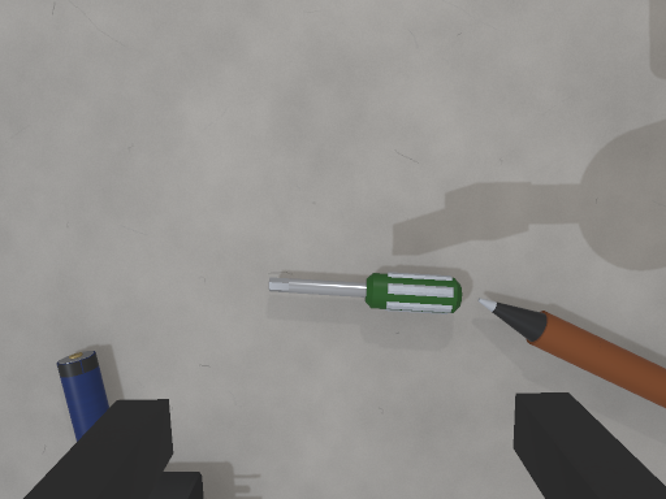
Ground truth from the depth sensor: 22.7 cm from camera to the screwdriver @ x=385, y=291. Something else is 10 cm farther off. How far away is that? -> 32.7 cm
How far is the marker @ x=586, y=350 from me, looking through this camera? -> ~22.8 cm
